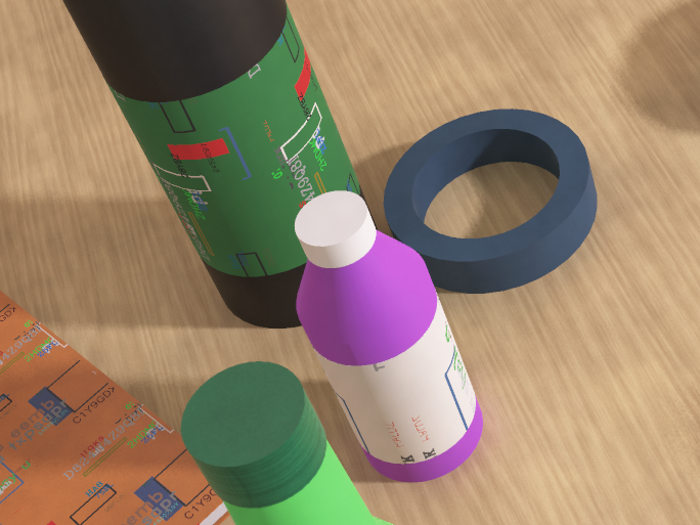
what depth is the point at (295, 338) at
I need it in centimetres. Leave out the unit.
79.8
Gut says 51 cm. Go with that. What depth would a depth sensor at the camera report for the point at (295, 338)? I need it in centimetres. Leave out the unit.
79.8
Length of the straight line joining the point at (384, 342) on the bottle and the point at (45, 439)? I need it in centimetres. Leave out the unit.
21.9
